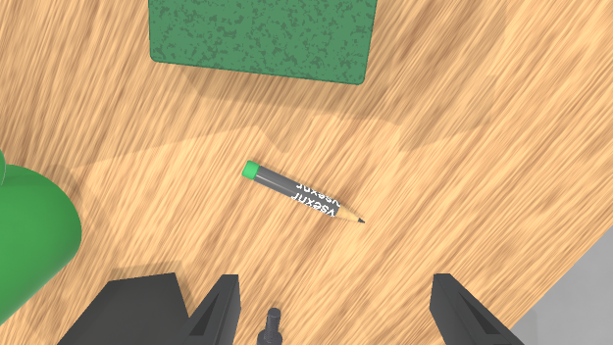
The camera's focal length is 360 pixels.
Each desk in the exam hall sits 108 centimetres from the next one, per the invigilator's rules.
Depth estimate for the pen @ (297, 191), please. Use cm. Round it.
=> 23 centimetres
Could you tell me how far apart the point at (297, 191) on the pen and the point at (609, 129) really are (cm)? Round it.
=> 20 centimetres
